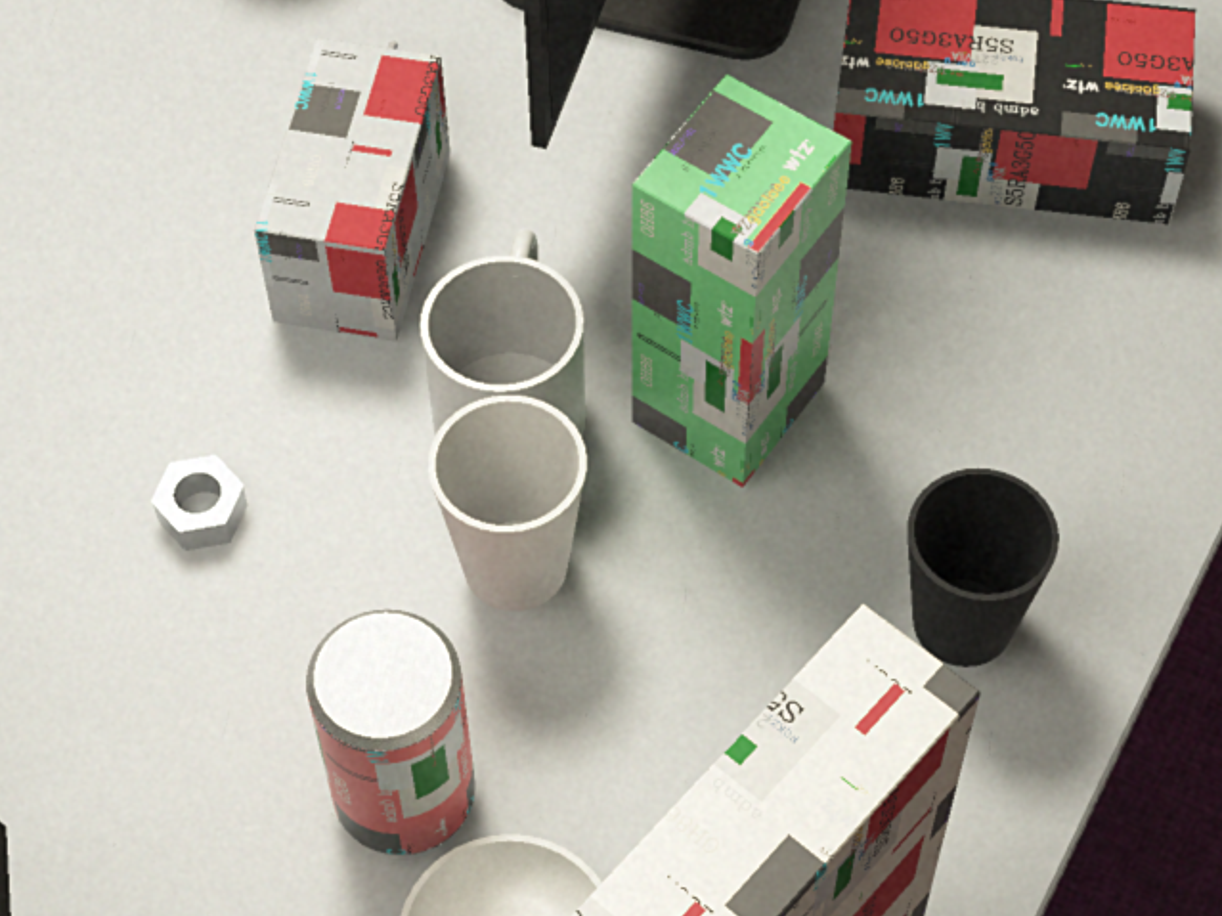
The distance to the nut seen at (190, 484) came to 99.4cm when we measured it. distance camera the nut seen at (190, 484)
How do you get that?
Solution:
Depth = 99.4 cm (from the question)
So the depth is 99.4 cm.
